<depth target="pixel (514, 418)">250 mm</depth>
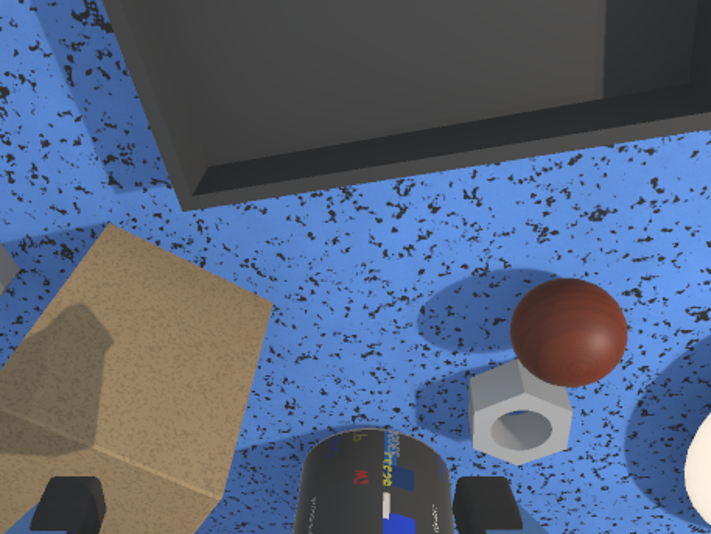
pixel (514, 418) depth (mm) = 250
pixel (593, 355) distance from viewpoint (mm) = 189
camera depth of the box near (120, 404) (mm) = 160
